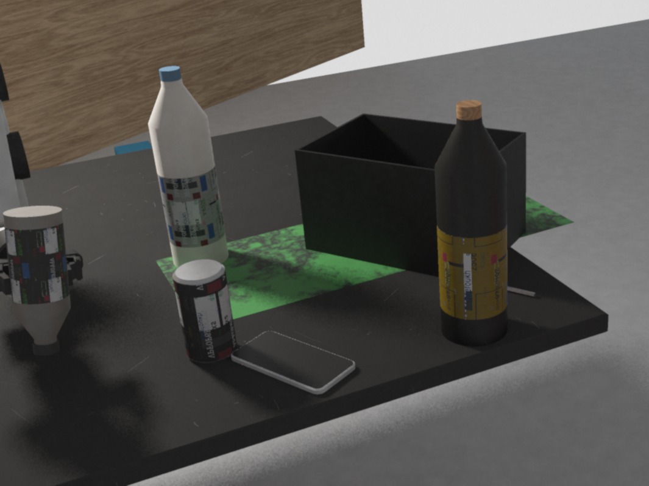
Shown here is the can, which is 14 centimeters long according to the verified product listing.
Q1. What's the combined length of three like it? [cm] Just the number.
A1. 42

